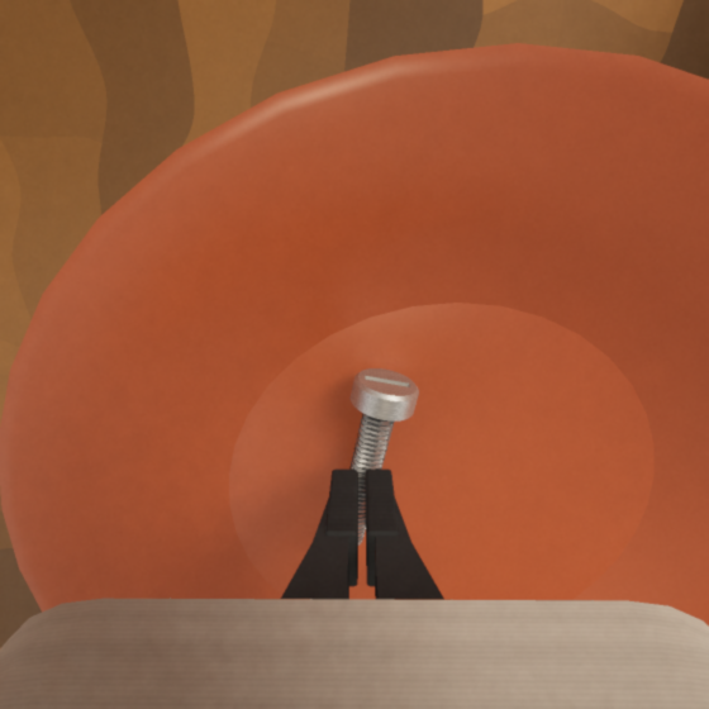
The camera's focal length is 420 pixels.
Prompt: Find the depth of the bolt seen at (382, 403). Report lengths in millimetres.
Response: 91 millimetres

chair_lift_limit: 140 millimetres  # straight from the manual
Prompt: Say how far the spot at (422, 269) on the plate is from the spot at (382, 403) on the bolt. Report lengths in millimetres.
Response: 30 millimetres

